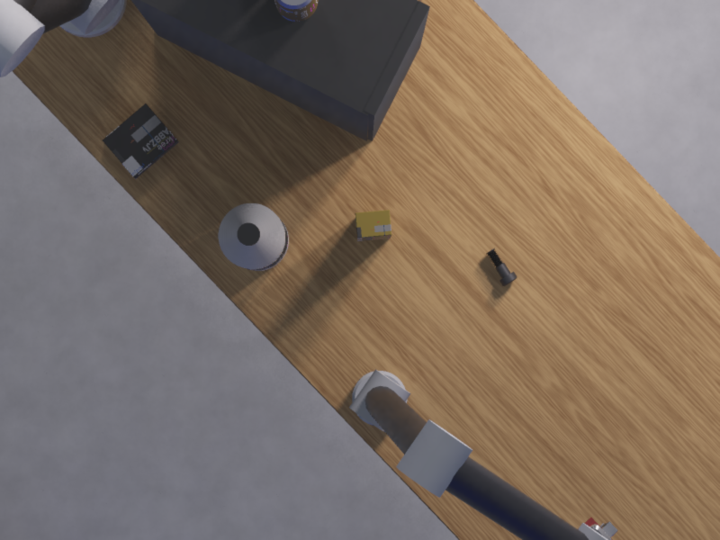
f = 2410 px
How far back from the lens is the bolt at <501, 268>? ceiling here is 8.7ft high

11.3ft

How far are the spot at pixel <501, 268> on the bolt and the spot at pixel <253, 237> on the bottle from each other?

1.5ft

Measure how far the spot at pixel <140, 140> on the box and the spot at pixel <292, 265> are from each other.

0.9ft

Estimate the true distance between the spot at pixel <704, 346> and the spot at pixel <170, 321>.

4.2ft

